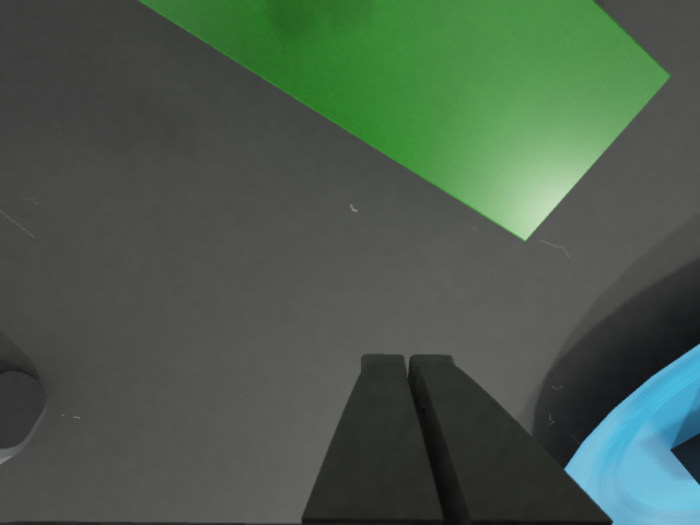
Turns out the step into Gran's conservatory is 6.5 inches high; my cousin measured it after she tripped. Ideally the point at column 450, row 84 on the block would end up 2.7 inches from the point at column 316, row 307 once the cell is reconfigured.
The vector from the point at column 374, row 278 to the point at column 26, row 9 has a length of 4.8 inches.
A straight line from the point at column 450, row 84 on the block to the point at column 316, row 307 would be 3.6 inches long.
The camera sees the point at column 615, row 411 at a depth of 7.1 inches.
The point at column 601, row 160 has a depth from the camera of 5.8 inches.
